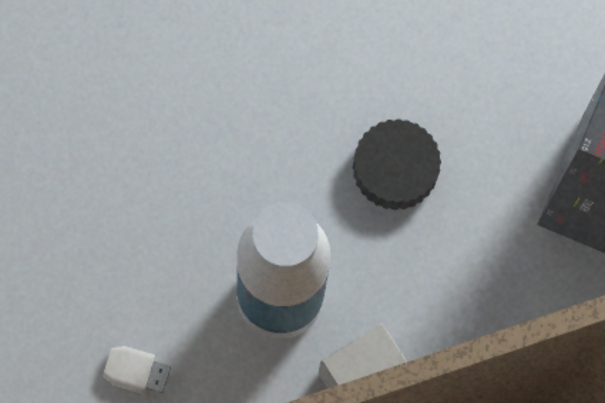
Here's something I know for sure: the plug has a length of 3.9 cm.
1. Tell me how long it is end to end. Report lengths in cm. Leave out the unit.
3.9
